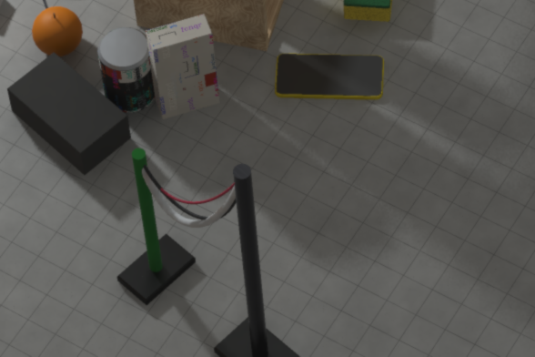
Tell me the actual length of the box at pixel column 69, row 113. 0.17 metres.
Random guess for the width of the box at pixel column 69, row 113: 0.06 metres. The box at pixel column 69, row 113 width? 0.1 metres.
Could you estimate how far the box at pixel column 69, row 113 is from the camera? 3.67 metres.
